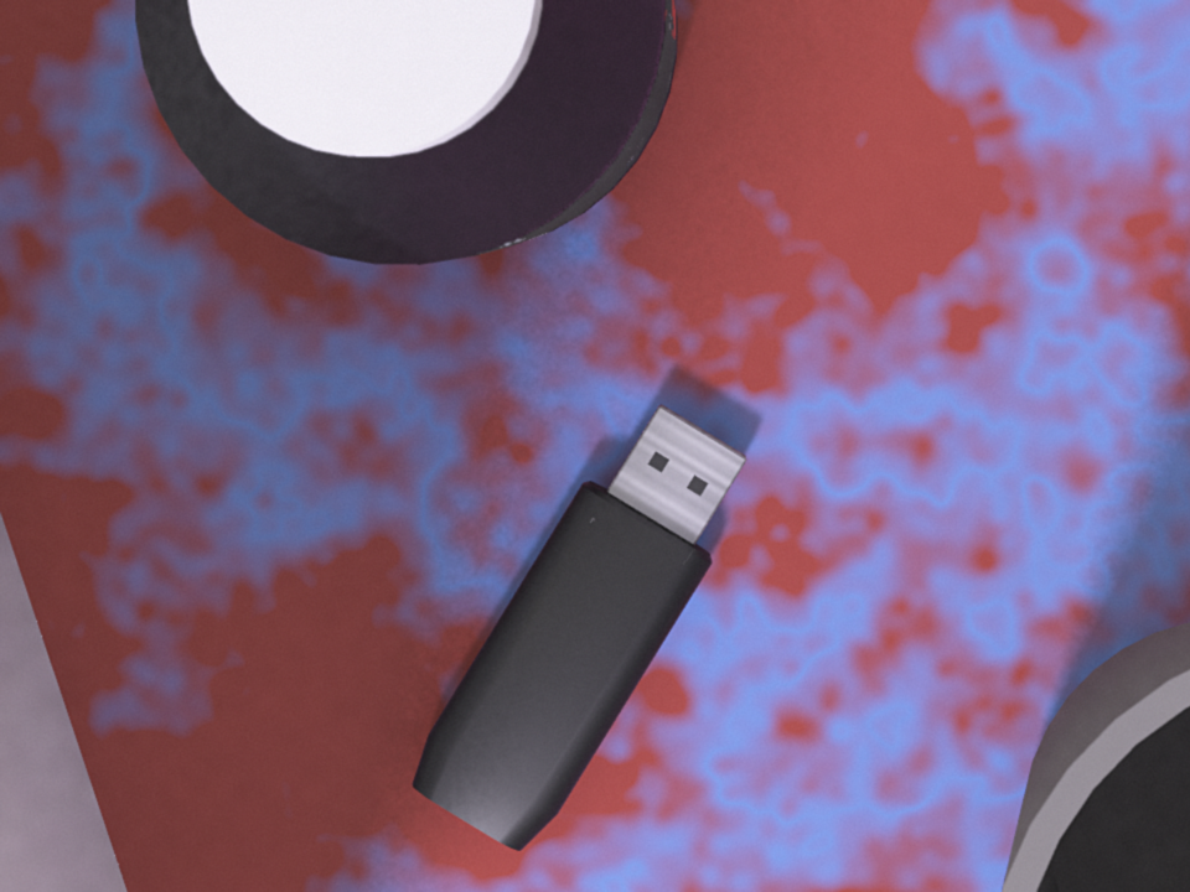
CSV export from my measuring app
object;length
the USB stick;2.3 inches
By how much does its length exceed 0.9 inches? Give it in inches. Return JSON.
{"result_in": 1.4}
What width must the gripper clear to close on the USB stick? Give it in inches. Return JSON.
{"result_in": 0.8}
